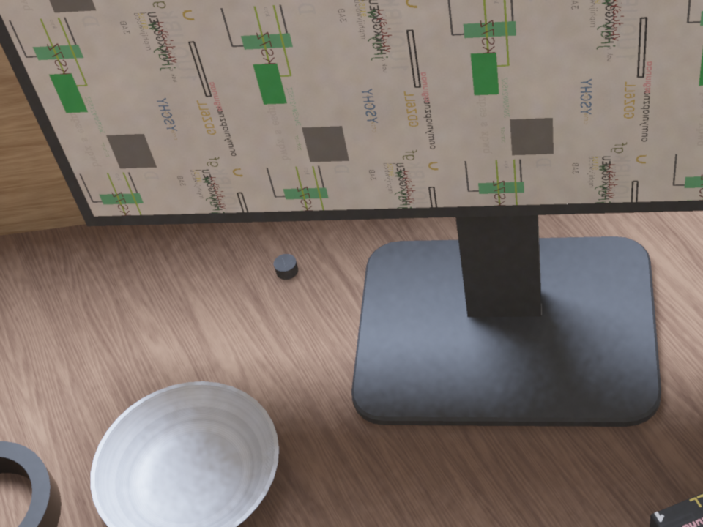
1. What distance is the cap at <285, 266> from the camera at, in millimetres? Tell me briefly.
About 941 millimetres from the camera.
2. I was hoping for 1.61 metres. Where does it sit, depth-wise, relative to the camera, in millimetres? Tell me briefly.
Roughly 941 millimetres from the viewpoint.
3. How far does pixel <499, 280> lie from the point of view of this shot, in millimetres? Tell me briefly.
Estimated at 846 millimetres.
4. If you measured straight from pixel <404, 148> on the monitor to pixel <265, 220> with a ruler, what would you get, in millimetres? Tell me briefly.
Estimated: 122 millimetres.
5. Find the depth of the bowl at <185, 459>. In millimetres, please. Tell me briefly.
846 millimetres from the camera.
